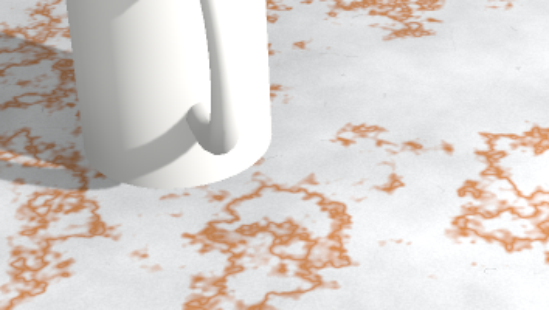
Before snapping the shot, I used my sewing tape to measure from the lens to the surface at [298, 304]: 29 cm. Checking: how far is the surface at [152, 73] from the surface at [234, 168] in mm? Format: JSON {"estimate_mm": 36}
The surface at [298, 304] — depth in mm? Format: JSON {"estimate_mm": 290}
